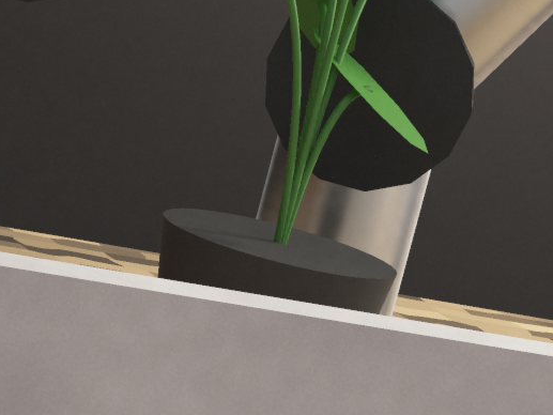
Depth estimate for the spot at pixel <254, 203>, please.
The depth of the spot at pixel <254, 203> is 7.5 ft.
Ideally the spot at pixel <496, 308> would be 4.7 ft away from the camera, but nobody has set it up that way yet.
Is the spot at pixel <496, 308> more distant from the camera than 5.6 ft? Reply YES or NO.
YES.
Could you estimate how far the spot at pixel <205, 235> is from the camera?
The spot at pixel <205, 235> sits 4.9 ft from the camera.
